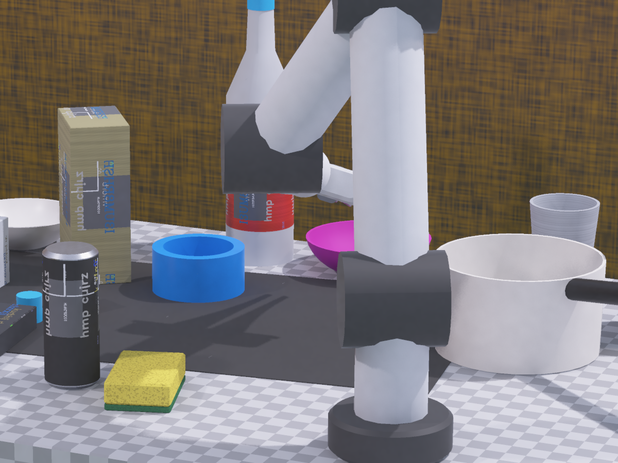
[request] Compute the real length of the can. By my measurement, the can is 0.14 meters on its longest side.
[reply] 0.14 meters, as you mentioned.
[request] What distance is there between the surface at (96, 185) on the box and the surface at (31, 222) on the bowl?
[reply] It comes to 0.24 meters.
